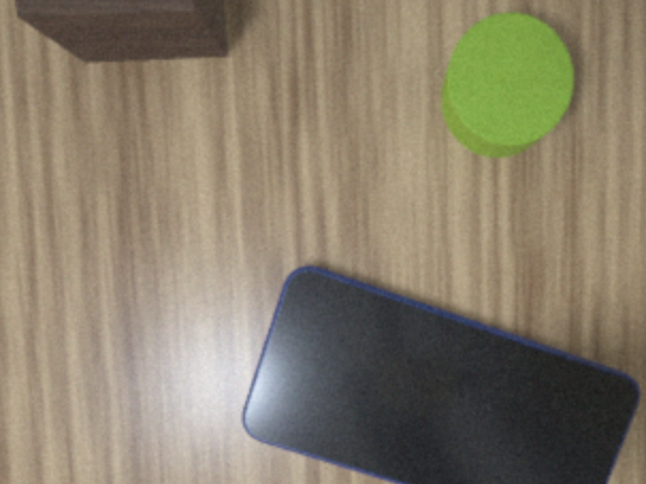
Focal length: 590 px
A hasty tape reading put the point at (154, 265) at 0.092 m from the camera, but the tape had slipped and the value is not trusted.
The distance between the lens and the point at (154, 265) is 0.233 m.
